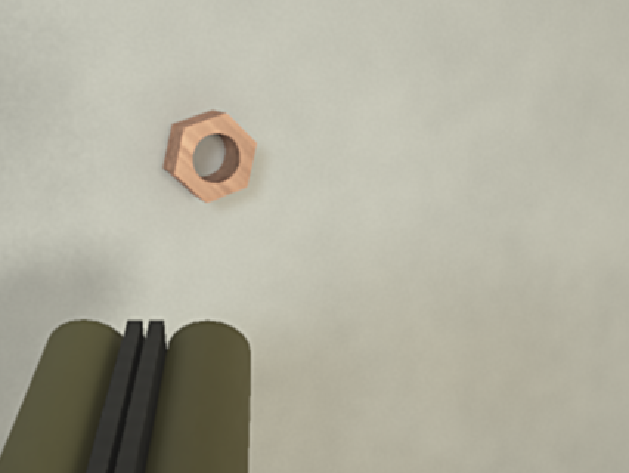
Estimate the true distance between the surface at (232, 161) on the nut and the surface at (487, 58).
89mm

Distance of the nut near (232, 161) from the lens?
168mm

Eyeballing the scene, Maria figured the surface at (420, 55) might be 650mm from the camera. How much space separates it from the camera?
195mm

